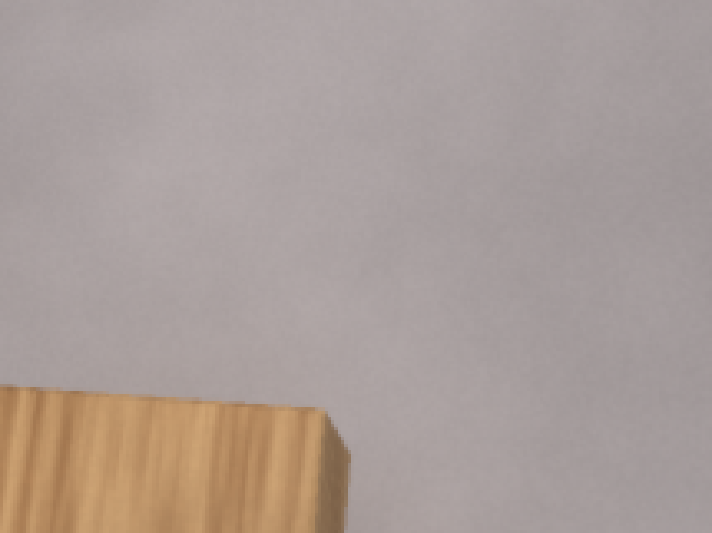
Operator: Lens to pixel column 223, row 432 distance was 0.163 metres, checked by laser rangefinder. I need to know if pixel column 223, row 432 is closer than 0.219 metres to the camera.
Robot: Yes.
